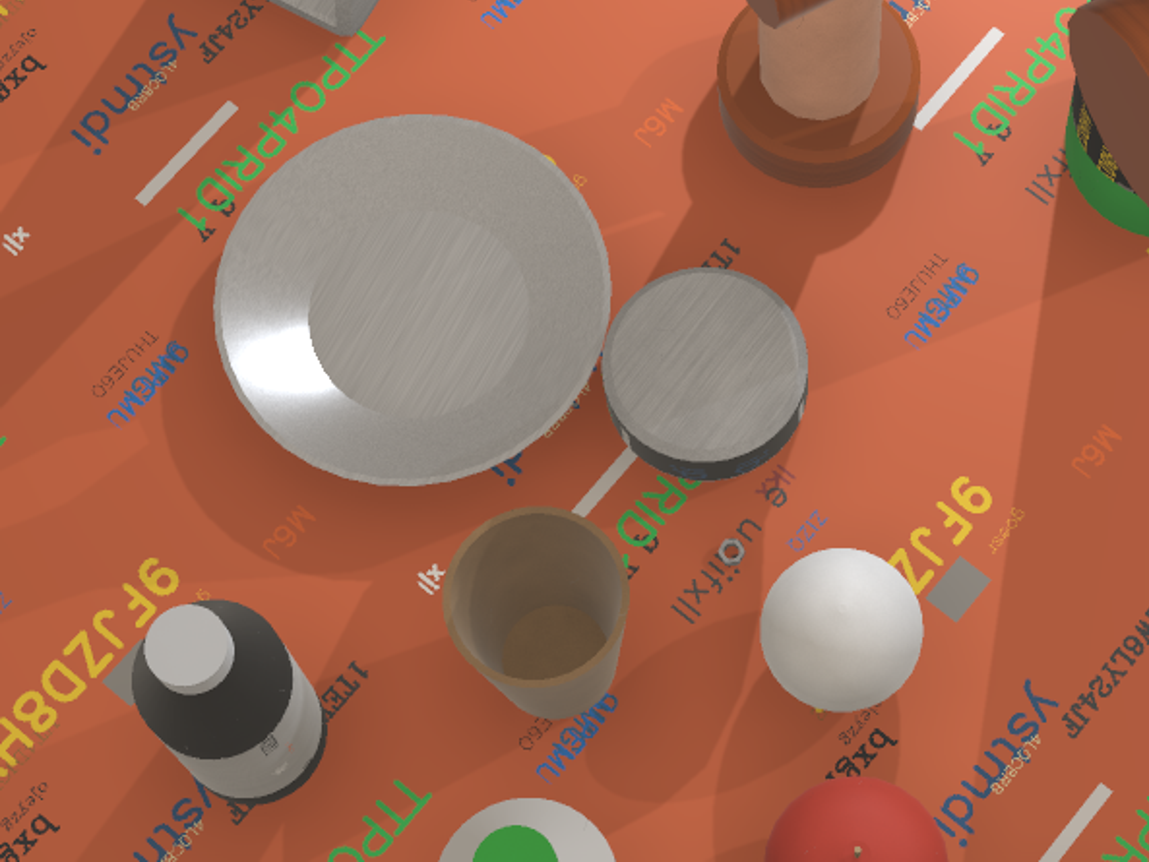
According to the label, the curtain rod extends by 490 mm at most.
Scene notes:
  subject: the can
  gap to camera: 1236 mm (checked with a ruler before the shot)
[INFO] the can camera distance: 1236 mm
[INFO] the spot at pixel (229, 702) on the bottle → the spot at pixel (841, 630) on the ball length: 235 mm
